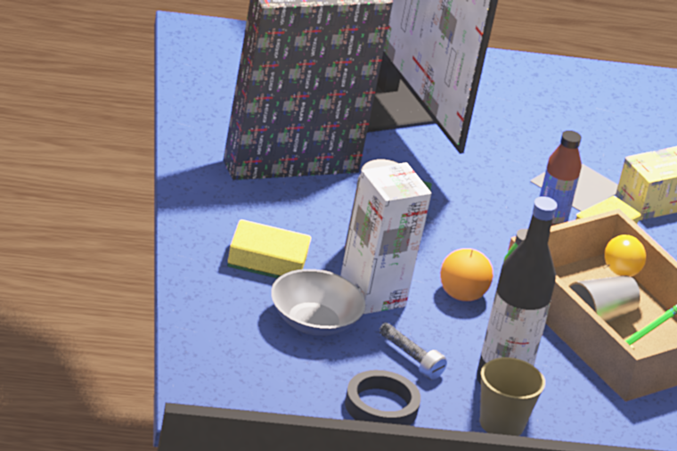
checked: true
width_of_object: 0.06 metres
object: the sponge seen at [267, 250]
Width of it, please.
0.06 metres
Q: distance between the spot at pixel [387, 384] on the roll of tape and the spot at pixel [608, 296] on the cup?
0.3 metres
